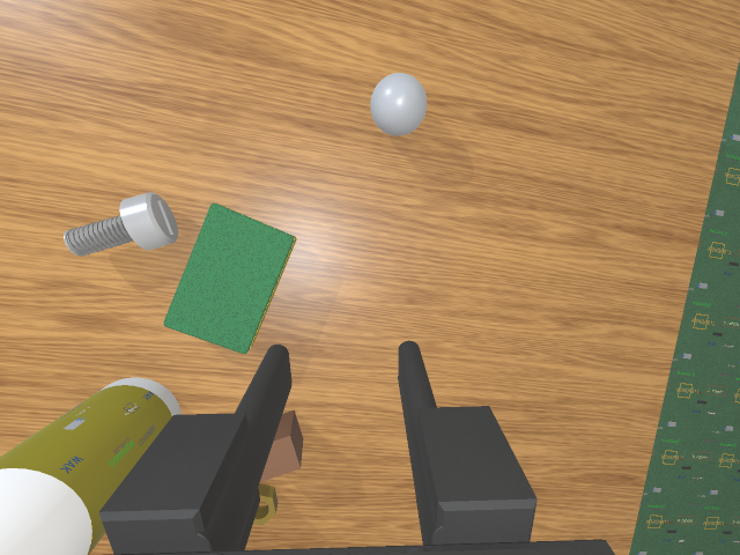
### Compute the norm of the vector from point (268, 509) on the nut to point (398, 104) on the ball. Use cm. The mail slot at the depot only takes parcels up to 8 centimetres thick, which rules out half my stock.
33.9 centimetres

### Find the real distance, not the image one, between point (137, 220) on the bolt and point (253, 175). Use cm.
8.8 centimetres

